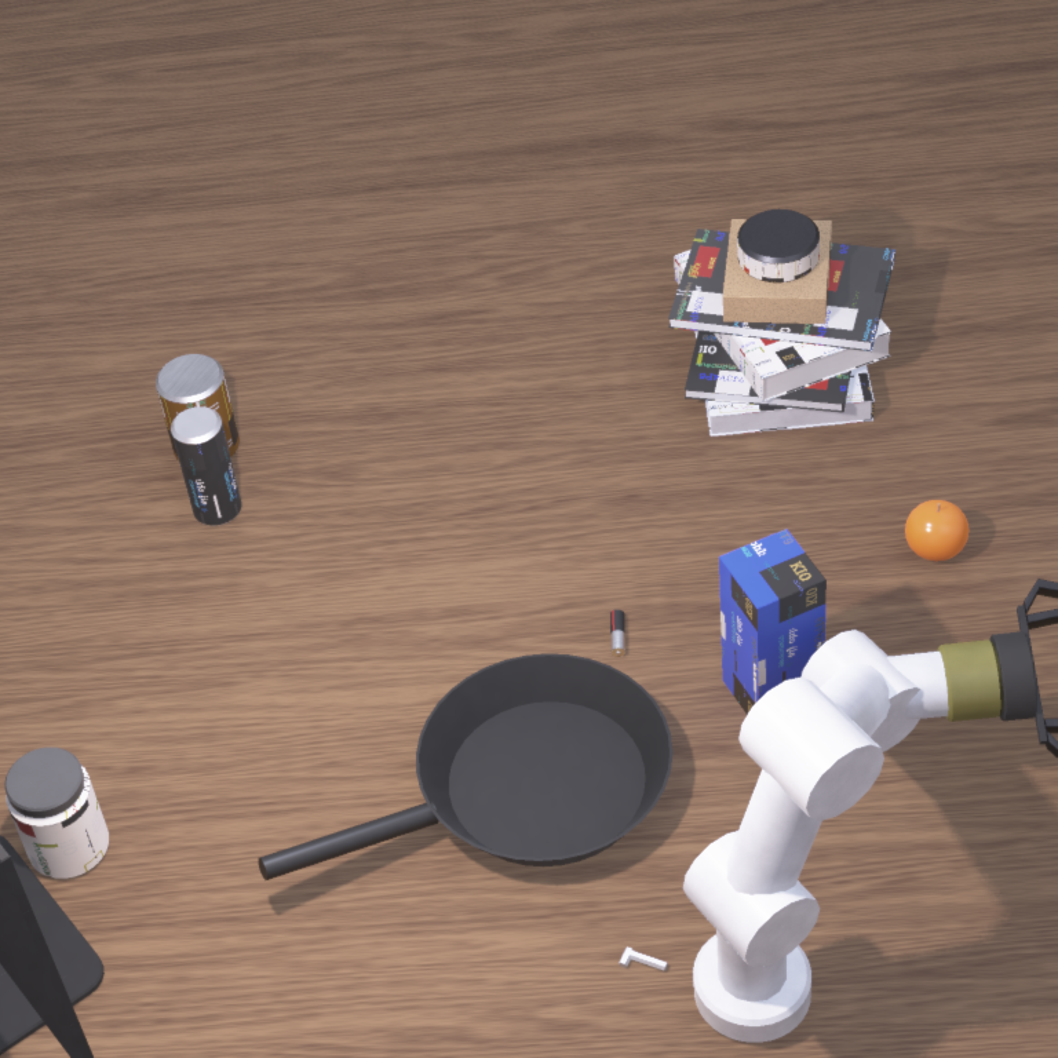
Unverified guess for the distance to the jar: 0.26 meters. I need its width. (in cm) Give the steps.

Depth ≈ 218.9 cm
Edges: (16, 827), (95, 798)
Size in the image = sqrt((95 - 16)^2 + (827 - 798)^2) = 84 px
Focal length ≈ 2380 px
Real size = depth * size in the image / focal length = 218.9 * 84 / 2380 = 7.7 cm
